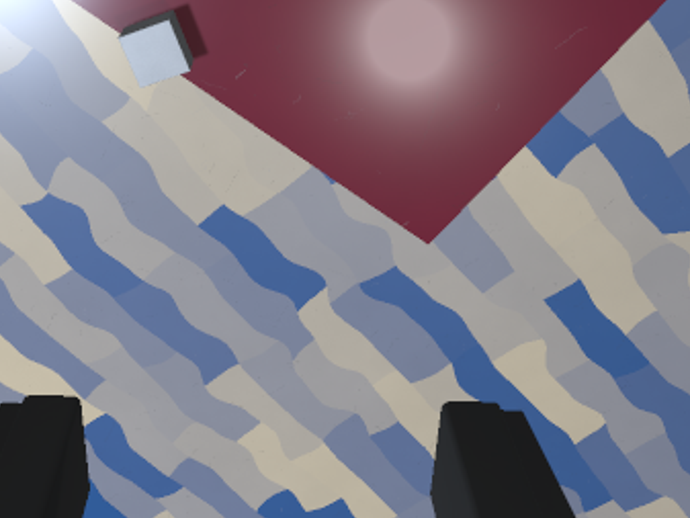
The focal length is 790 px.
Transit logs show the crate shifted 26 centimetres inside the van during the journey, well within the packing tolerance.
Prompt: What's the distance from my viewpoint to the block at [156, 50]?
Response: 42 centimetres.

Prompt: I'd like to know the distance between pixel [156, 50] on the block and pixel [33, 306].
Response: I'd say 22 centimetres.

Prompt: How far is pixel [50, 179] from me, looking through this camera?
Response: I'd say 48 centimetres.

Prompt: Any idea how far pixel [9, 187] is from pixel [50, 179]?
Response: I get 3 centimetres.

